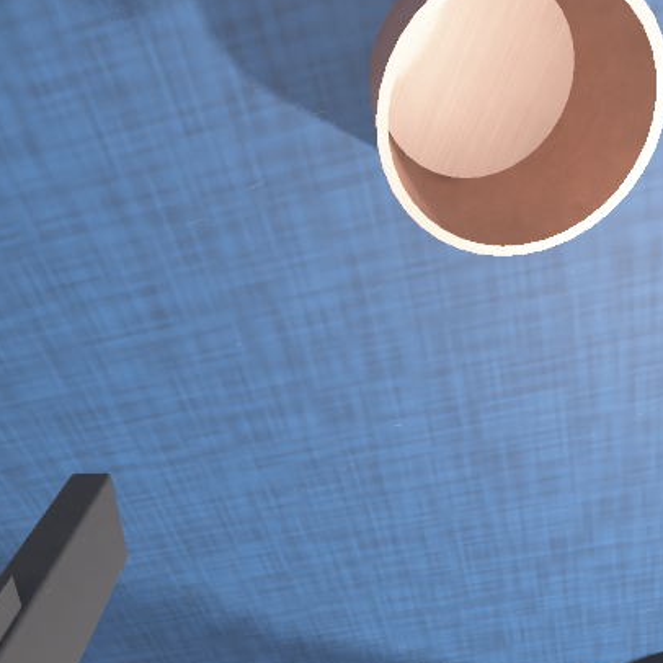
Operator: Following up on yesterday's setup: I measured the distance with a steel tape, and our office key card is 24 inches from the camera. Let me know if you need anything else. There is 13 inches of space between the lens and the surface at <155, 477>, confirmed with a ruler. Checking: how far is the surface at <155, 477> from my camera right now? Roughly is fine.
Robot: The answer is 13 inches.
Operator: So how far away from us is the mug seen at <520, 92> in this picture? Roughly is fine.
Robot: That's 9 inches.
